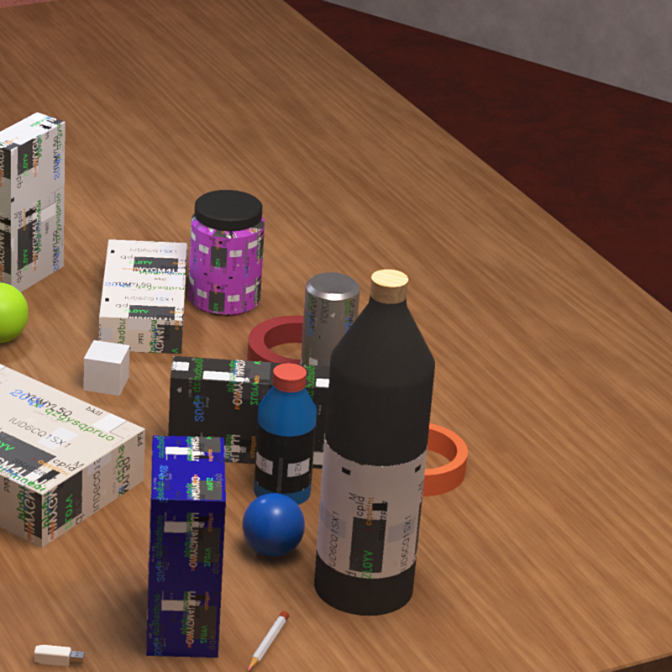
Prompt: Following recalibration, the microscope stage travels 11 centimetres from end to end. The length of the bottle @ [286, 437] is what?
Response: 12 centimetres.

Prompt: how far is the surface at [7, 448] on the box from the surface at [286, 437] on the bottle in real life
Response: 26 centimetres.

